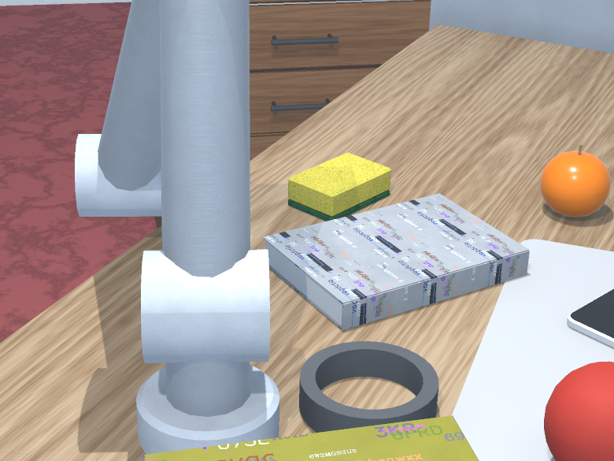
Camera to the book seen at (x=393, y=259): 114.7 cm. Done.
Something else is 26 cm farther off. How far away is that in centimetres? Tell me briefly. It works out to 140.7 cm.
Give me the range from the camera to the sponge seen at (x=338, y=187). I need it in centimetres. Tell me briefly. Relative to the camera, the sponge seen at (x=338, y=187) sits at a depth of 128 cm.
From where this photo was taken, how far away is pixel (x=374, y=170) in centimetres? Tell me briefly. Along the camera's viewing axis, pixel (x=374, y=170) is 132.1 cm out.
